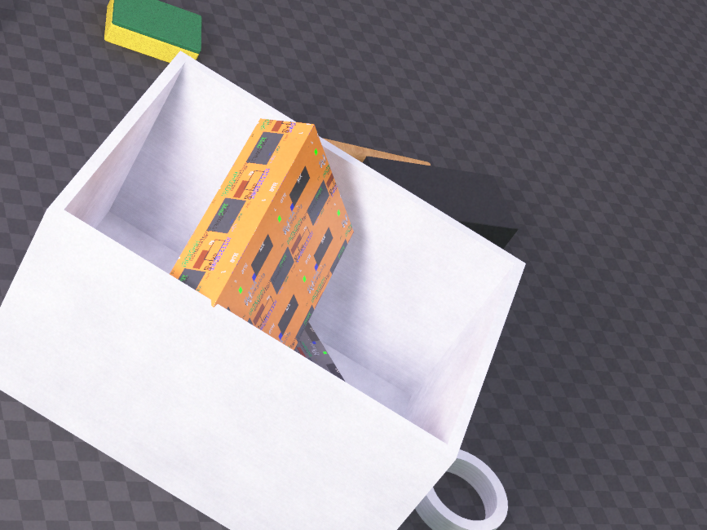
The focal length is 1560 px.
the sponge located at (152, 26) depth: 1.86 meters.
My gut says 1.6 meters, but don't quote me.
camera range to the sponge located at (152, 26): 1.86 meters.
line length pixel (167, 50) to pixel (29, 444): 0.63 meters.
